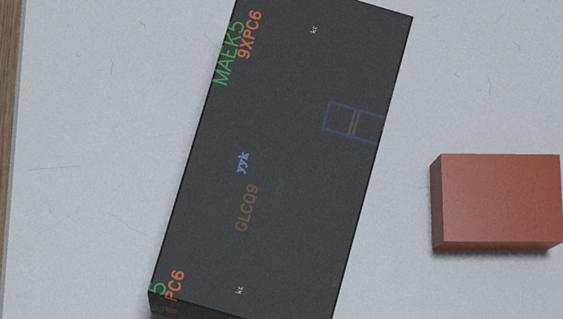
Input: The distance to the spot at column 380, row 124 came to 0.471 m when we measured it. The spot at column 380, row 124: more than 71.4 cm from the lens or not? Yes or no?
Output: No.
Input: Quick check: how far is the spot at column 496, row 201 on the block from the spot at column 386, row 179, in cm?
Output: 4.8 cm
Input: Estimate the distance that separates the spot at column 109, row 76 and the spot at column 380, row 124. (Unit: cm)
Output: 13.2 cm
